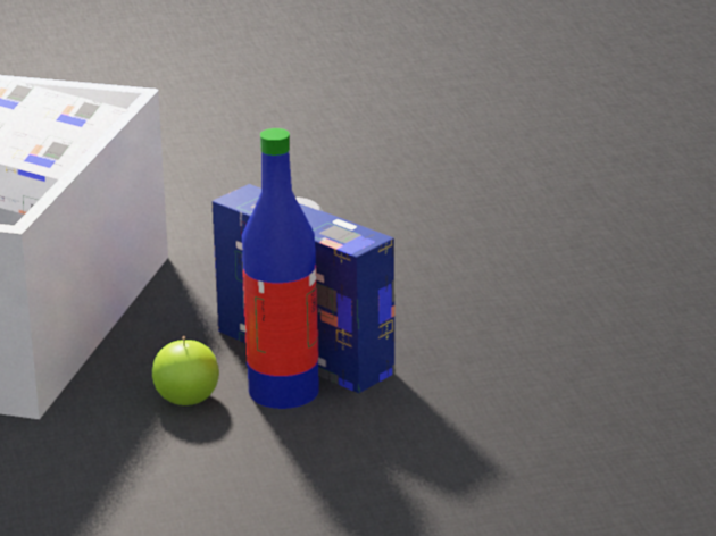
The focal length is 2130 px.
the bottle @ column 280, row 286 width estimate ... 8 cm
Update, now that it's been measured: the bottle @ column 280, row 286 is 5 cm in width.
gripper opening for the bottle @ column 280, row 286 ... 5 cm
